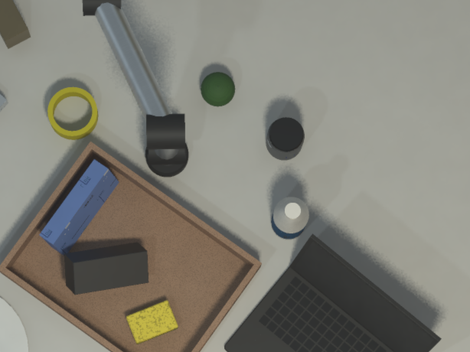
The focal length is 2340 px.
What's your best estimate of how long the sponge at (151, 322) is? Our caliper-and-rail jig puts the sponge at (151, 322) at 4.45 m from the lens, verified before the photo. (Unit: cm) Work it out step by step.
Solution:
Depth = 445.0 cm (given)
Edge pixels: (131, 330), (172, 314)
Apparent size = sqrt((172 - 131)**2 + (330 - 314)**2) = 44 px
Actual size = depth * apparent size / focal length = 445.0 * 44 / 2340 = 8.4 cm
